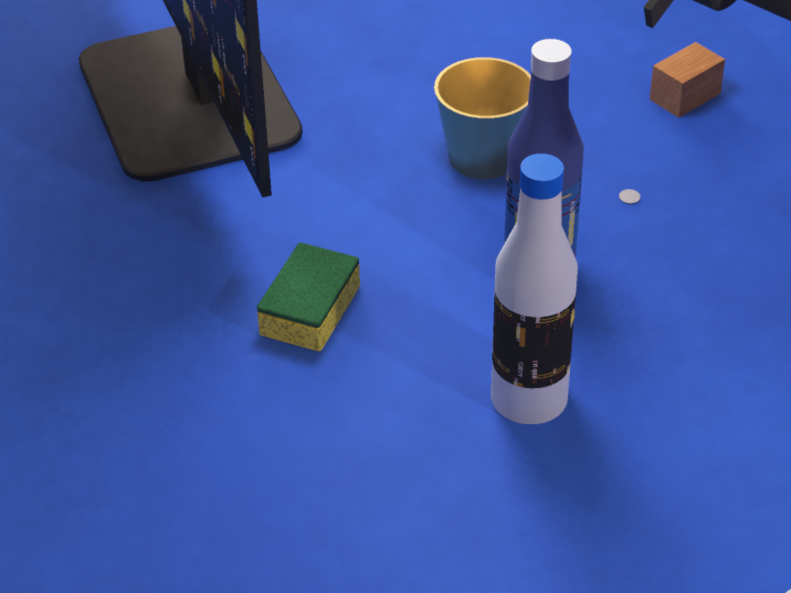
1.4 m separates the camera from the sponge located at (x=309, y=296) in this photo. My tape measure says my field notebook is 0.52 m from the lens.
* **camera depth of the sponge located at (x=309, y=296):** 1.4 m
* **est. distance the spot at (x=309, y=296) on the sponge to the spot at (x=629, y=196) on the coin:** 0.32 m
